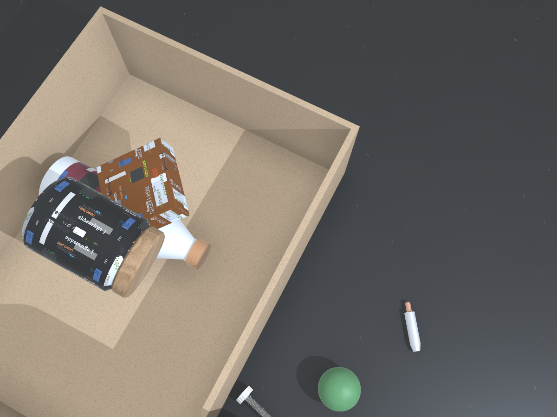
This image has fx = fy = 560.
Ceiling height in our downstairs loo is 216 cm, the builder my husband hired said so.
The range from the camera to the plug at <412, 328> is 59 cm.
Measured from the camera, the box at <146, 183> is 54 cm away.
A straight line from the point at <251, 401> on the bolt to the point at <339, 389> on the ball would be 9 cm long.
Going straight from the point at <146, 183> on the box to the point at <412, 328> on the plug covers 31 cm.
